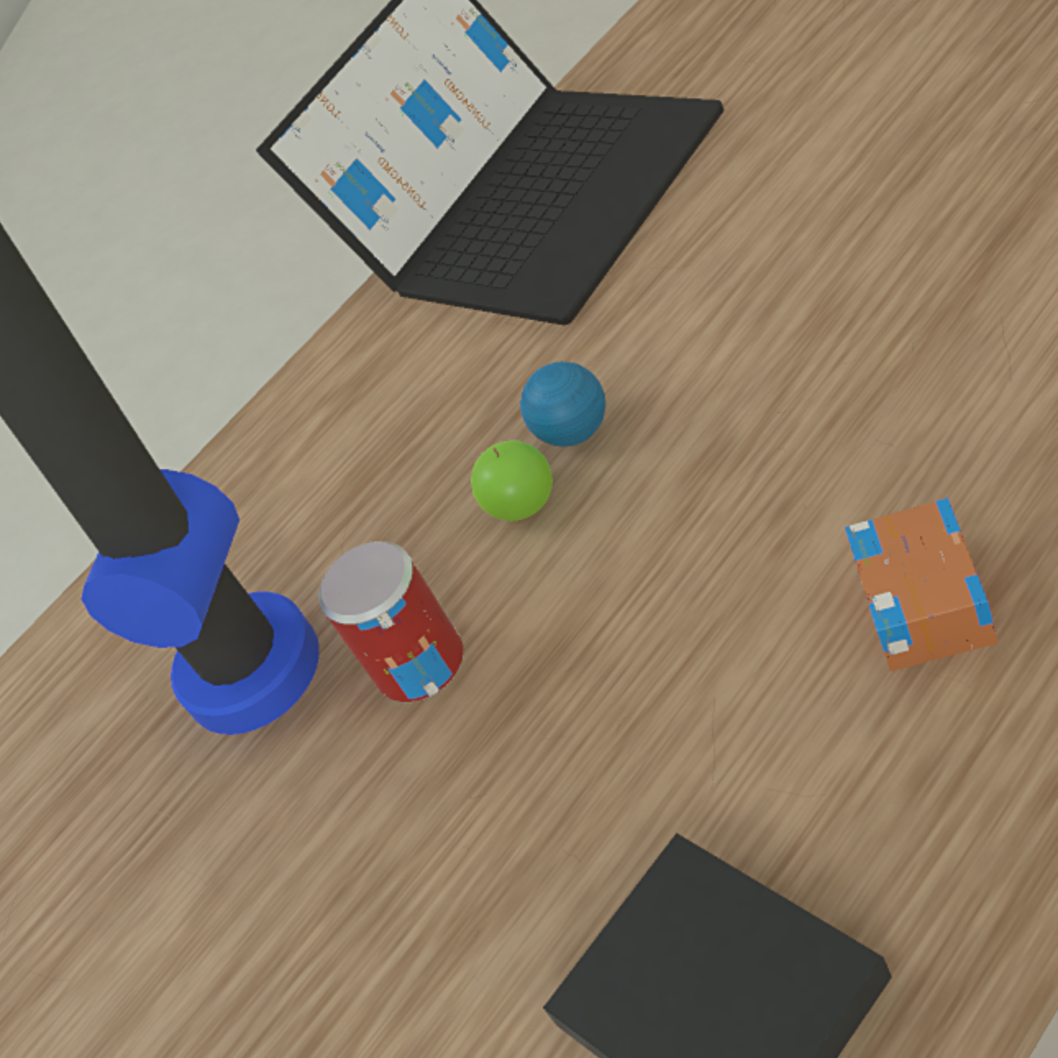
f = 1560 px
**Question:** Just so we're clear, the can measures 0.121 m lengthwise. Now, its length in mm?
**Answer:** 121 millimetres

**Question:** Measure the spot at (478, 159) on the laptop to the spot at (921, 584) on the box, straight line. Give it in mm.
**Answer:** Roughly 709 millimetres

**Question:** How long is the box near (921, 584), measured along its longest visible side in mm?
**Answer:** Roughly 97 millimetres

